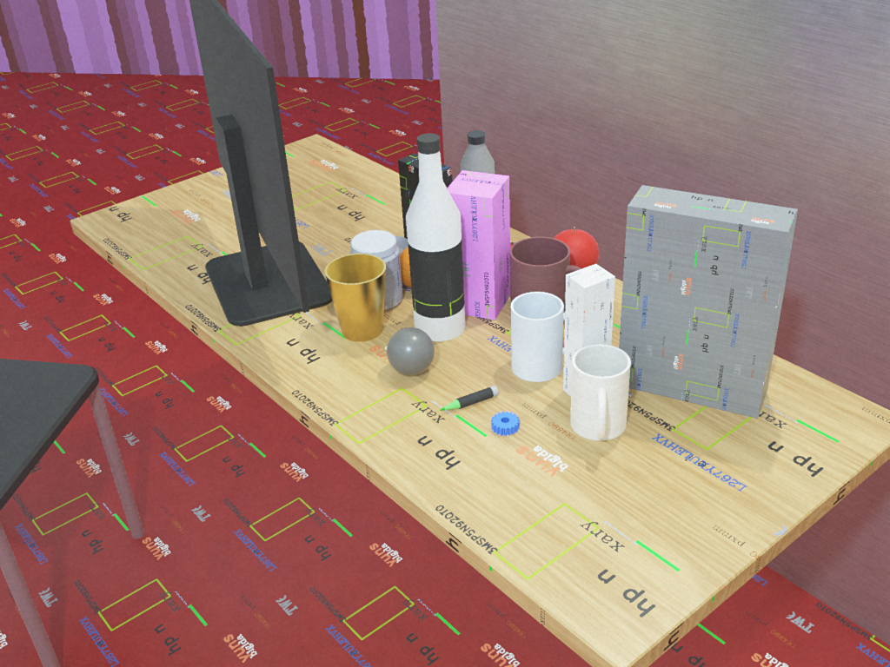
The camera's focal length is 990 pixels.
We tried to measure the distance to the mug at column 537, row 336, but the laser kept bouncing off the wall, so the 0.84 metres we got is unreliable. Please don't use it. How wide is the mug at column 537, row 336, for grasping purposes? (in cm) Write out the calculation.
Distance from the camera ≈ 132.8 cm
Endpoints: (511, 336), (562, 336)
Apparent size = 562 - 511 = 51 px
Real size = distance from the camera * apparent size / focal length = 132.8 * 51 / 990 = 6.8 cm
